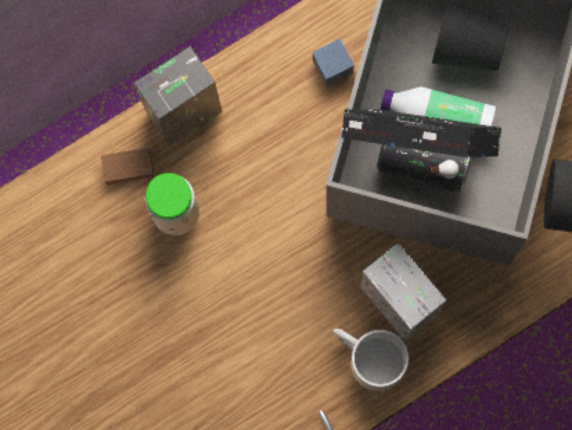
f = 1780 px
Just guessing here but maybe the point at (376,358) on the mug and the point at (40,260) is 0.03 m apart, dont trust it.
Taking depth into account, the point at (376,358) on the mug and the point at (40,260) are 0.48 m apart.
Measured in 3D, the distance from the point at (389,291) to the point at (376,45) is 0.36 m.
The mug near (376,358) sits 2.41 m from the camera.
